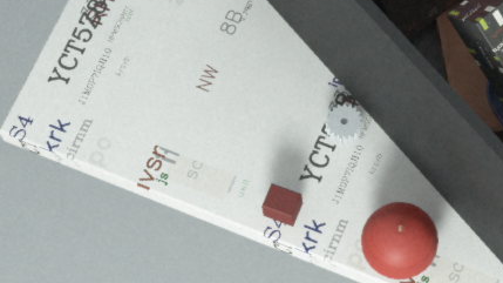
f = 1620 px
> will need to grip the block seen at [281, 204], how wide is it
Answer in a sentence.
For the block seen at [281, 204], the width is 0.03 metres.
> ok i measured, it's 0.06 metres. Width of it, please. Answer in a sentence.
Edge to edge, the block seen at [281, 204] spans 0.06 metres.
